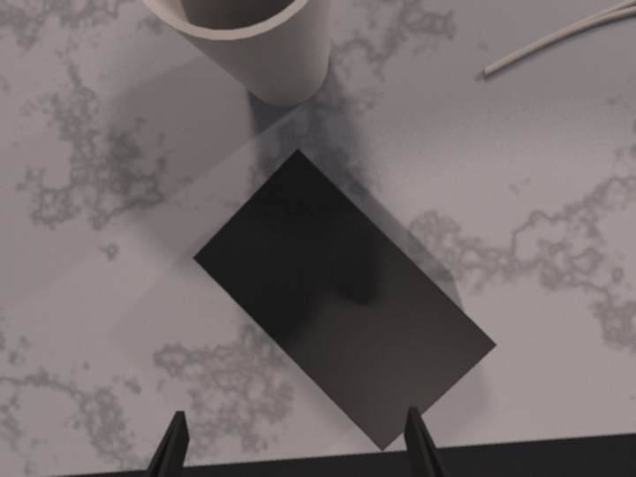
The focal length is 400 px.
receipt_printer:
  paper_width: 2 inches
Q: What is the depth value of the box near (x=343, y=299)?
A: 7.2 inches
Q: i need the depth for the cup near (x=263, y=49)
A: 5.4 inches
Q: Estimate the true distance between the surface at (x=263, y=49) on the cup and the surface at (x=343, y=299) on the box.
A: 4.3 inches
